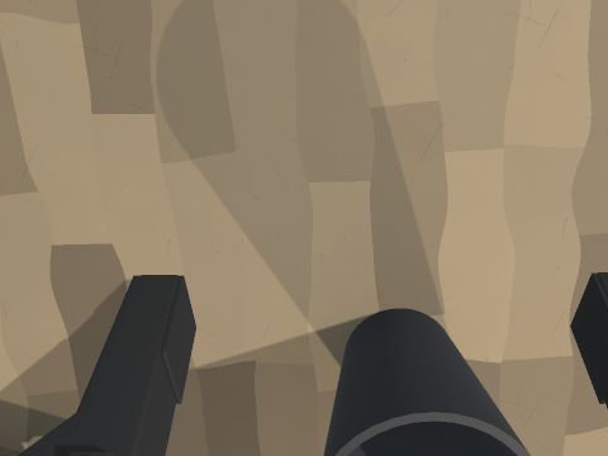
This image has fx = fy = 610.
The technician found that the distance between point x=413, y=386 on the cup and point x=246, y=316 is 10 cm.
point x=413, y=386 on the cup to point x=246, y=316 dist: 10 cm.
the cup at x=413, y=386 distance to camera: 18.6 cm.
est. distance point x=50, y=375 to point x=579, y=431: 24.4 cm.
